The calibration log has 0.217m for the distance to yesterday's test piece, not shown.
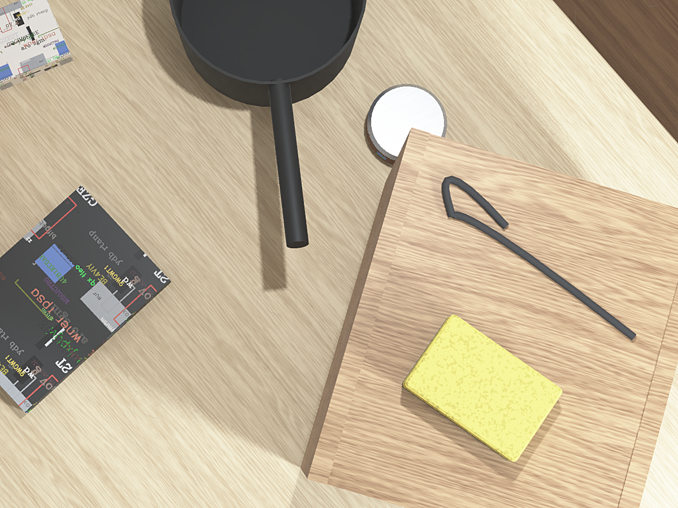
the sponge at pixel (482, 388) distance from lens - 1.184m
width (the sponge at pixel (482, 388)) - 0.075m
